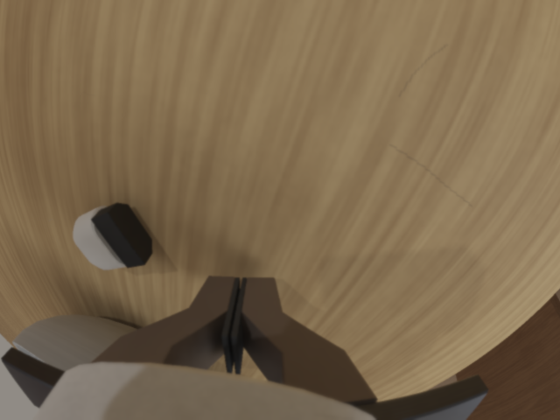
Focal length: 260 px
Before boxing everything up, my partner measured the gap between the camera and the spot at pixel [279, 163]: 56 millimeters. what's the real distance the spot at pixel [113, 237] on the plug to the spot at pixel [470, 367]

Roughly 1612 millimeters.

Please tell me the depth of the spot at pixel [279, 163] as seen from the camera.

56 millimeters.

